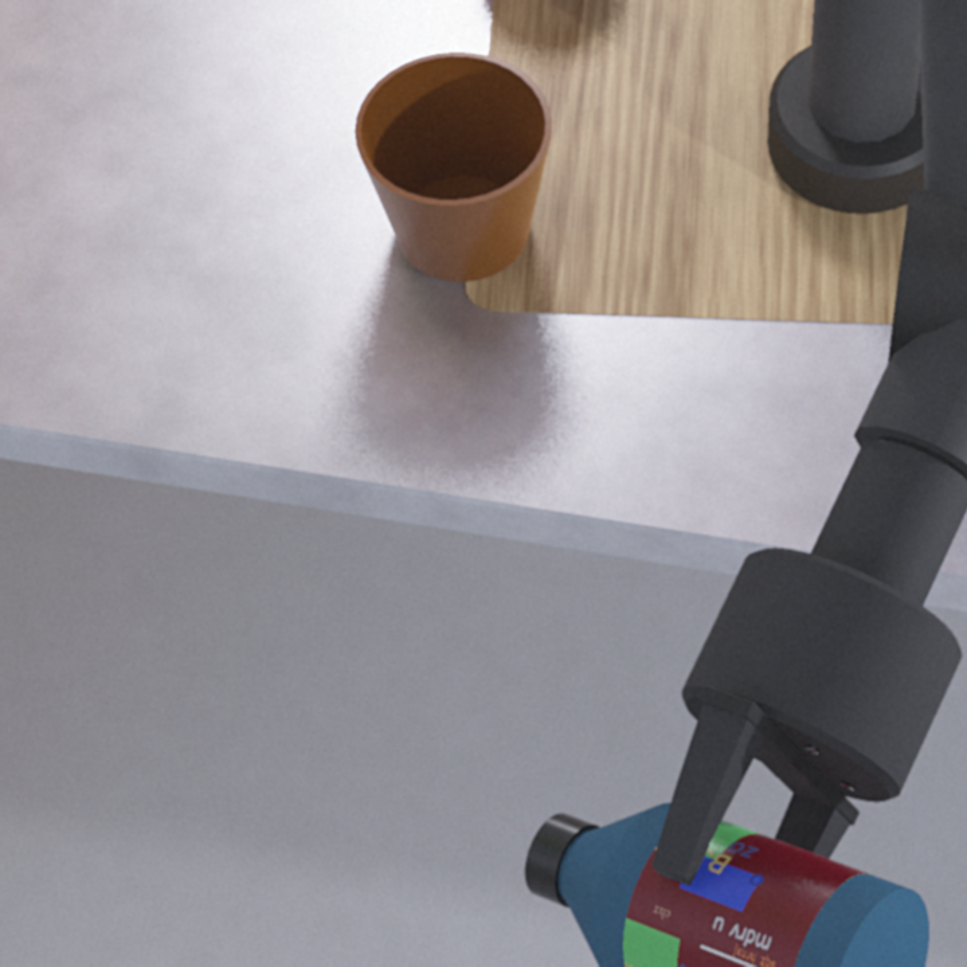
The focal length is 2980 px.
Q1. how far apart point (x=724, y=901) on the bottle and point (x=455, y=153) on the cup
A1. Approx. 55 cm.

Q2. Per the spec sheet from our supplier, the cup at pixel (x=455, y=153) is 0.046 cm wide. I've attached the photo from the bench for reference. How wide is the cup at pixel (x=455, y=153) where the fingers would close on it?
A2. About 8.6 cm, going by the photo. Is 0.046 cm a typo?

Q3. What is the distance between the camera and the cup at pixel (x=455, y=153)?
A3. Approx. 141.1 cm.

